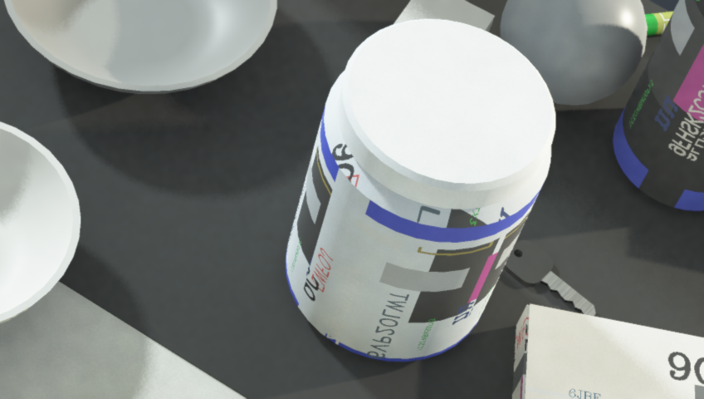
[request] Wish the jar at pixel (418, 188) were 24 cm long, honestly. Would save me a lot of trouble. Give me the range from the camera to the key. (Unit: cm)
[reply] 70 cm
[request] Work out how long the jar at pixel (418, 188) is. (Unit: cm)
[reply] 14 cm
